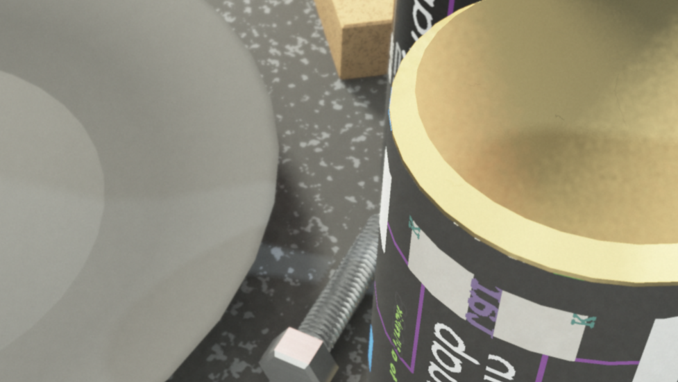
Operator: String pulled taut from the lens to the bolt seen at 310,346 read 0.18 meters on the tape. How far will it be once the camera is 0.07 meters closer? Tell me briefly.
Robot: It works out to 0.11 meters.
